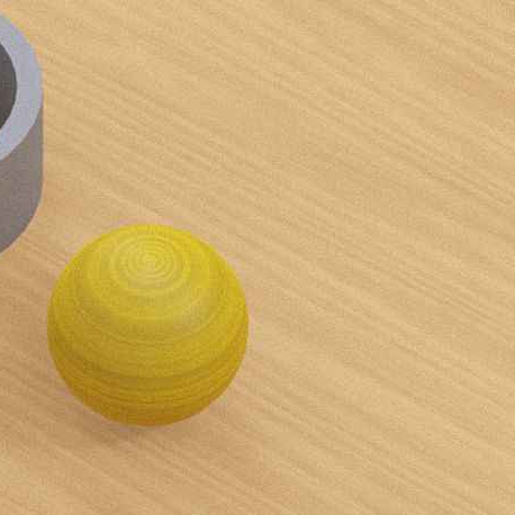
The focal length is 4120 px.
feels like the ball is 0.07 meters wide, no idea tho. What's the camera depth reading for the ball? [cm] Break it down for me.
Physical size ≈ 6.6 cm
Endpoints: (46, 324), (247, 324)
Size in pixels = 247 - 46 = 201 px
Depth = focal length * physical size / size in pixels = 4120 * 6.6 / 201 = 135.3 cm
